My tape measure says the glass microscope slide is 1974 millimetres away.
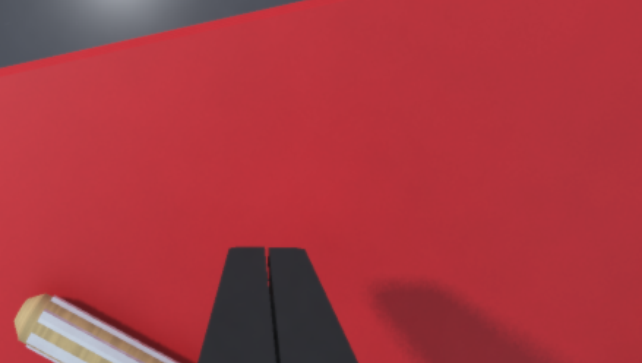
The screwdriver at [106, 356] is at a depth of 173 millimetres.
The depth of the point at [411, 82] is 179 millimetres.
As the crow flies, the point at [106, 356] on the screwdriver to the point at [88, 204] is 35 millimetres.
